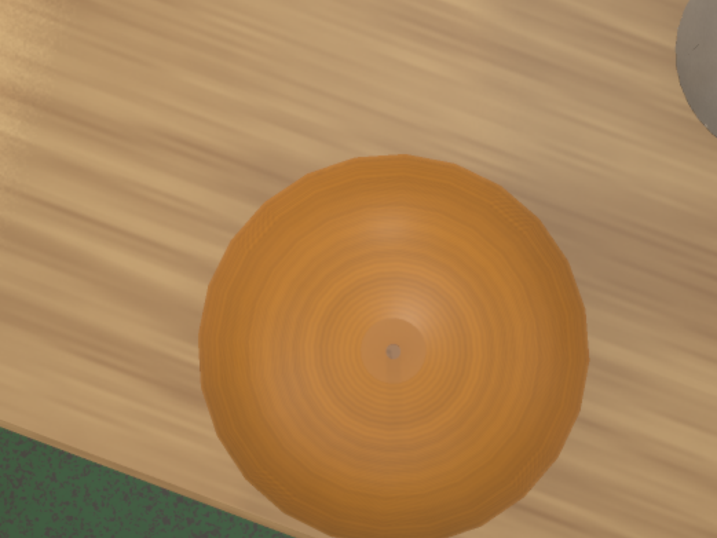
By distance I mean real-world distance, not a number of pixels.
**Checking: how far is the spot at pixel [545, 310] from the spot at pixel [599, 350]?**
The segment joining the spot at pixel [545, 310] and the spot at pixel [599, 350] has a length of 68 millimeters.

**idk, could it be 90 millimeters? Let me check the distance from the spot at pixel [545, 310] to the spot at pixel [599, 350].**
The Euclidean distance from the spot at pixel [545, 310] to the spot at pixel [599, 350] measures 68 millimeters.

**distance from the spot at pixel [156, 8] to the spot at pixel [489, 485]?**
As the crow flies, the spot at pixel [156, 8] to the spot at pixel [489, 485] is 146 millimeters.

